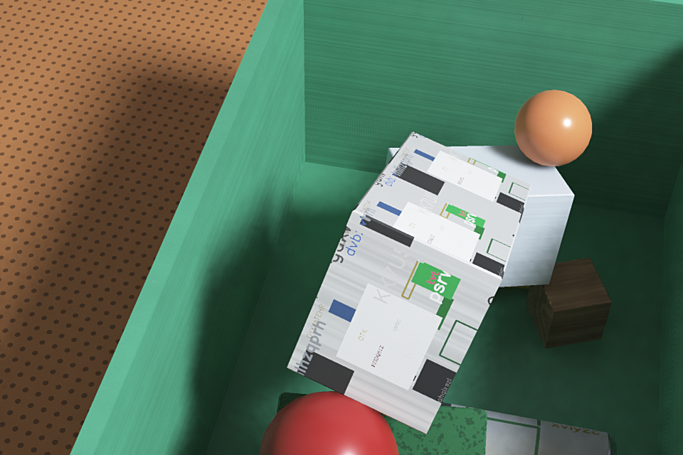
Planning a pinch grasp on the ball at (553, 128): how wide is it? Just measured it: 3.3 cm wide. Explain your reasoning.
Real size = 3.3 cm (given)
No estimate is needed, so the answer is 3.3 cm.
